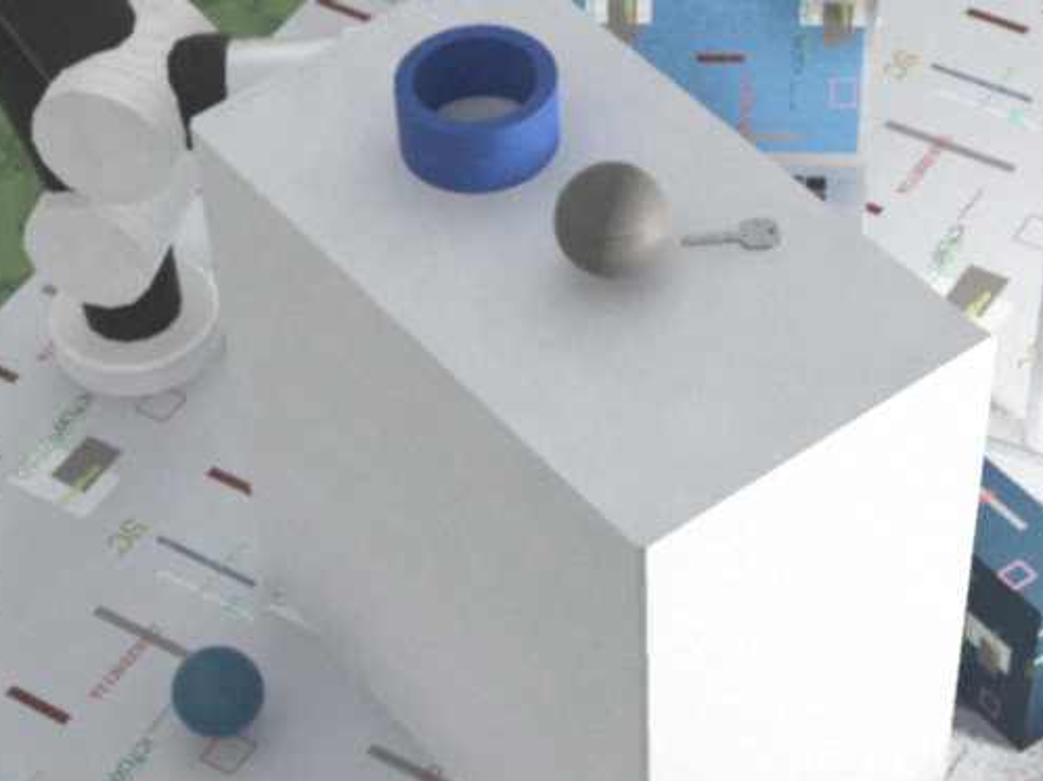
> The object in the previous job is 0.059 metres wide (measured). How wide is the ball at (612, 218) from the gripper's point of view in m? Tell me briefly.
About 0.07 metres.
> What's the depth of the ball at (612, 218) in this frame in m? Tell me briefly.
Around 1.7 metres.
